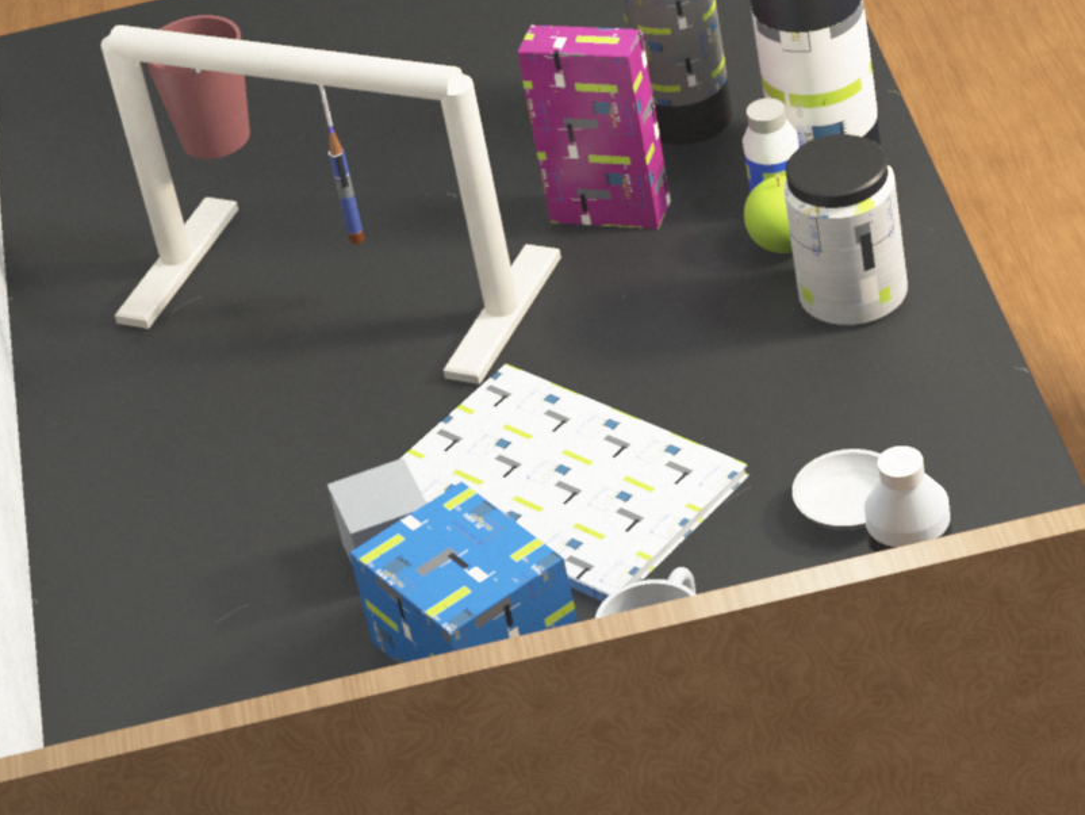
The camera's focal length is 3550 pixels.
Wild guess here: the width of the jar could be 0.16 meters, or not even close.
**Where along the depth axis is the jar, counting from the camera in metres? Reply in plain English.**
Roughly 2.66 meters from the viewpoint.

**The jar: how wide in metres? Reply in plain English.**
The jar: about 0.08 meters.

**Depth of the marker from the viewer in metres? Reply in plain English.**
About 2.79 meters.

